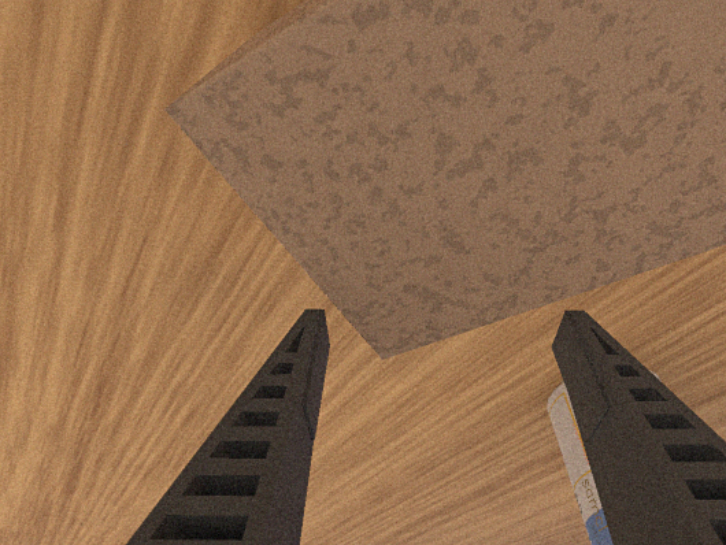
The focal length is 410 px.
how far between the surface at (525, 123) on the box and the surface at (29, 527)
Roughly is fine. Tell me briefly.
Roughly 63 centimetres in a straight line.
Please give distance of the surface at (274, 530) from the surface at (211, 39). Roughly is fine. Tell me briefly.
approx 15 centimetres
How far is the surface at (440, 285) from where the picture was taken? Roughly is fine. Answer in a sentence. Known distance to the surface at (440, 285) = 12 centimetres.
It's 12 centimetres away.
